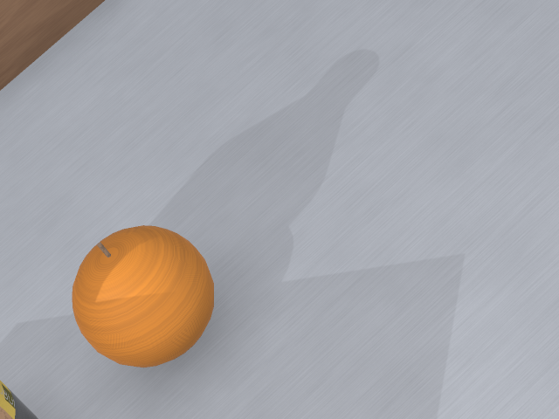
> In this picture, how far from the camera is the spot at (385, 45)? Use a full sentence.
The depth of the spot at (385, 45) is 38.7 inches.
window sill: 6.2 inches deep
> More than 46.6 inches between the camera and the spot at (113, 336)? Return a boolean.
False
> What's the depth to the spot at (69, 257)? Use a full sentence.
The depth of the spot at (69, 257) is 39.1 inches.
